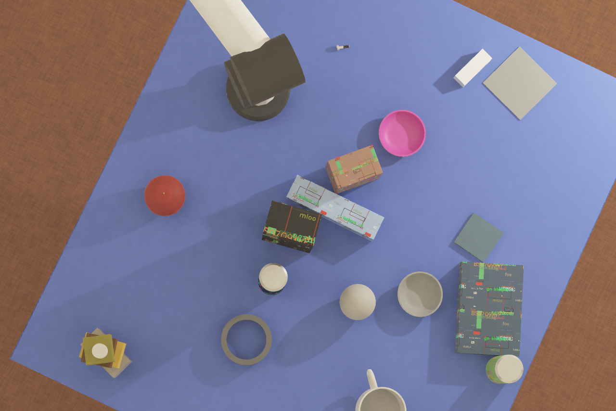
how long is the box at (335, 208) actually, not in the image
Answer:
0.2 metres
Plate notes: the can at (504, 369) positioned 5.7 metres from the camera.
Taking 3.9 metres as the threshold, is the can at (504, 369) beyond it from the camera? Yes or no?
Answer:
yes
